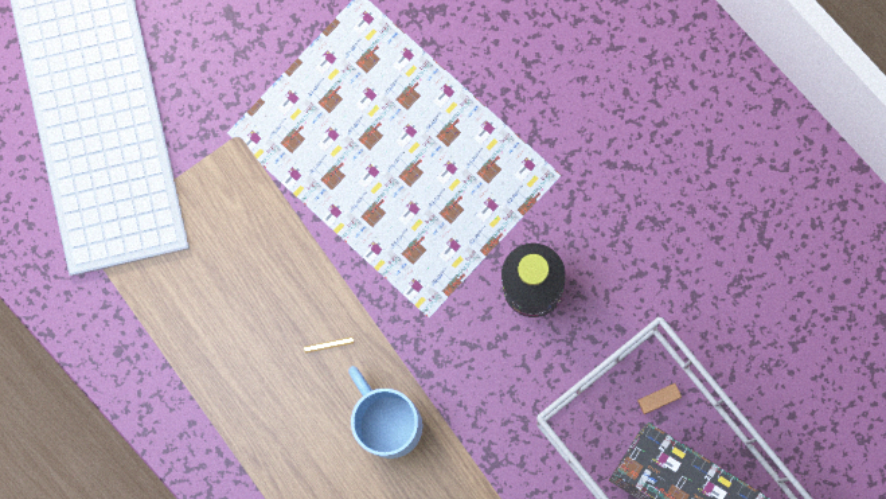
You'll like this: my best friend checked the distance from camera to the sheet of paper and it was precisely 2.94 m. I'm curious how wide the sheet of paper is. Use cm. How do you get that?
Distance ≈ 294.0 cm (given)
Edge pixels: (328, 225), (459, 83)
Apparent span = √((459 − 328)² + (225 − 83)²) = 193 px
Focal length ≈ 2090 px
Real span = distance × apparent span ÷ focal length = 294.0 × 193 ÷ 2090 = 27.1 cm
